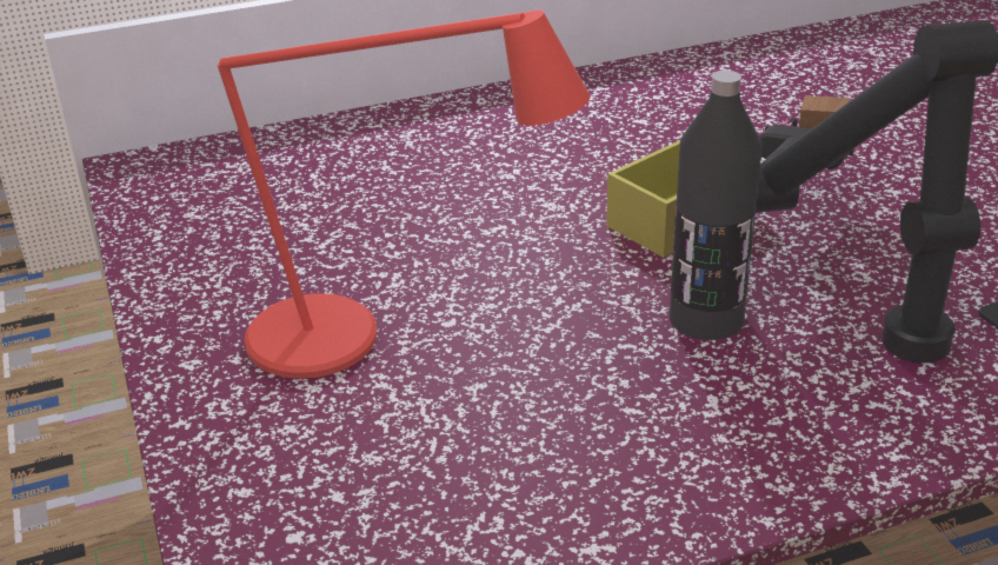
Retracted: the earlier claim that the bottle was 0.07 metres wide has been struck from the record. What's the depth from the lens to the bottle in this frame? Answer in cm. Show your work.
True size ≈ 8.4 cm
Edge pixels: (677, 201), (754, 209)
Size in pixels = √((754 - 677)² + (209 - 201)²) = 77 px
Focal length ≈ 1240 px
Depth = focal length · true size / size in pixels = 1240 · 8.4 / 77 = 135.3 cm
